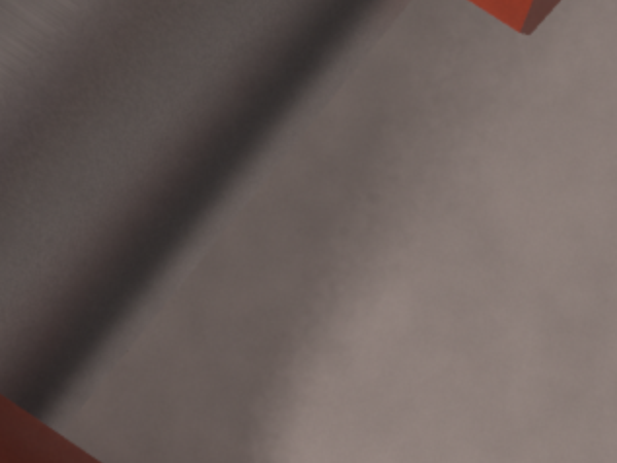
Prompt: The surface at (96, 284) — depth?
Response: Approximately 30.1 centimeters

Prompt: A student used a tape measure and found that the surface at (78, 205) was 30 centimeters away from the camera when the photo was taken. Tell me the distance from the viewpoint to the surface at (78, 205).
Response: 30 centimeters

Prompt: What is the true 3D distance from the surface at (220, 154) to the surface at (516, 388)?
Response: Approximately 47.2 centimeters

